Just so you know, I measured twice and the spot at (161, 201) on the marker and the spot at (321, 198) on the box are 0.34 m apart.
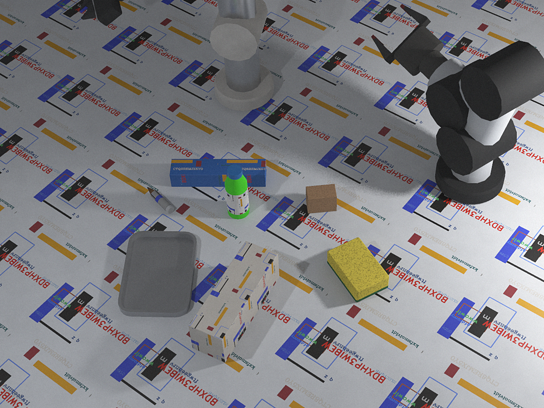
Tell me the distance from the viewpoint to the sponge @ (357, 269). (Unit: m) 1.92
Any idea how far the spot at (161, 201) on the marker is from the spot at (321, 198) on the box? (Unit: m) 0.34
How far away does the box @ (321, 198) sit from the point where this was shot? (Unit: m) 2.02
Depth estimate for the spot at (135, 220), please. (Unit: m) 2.06
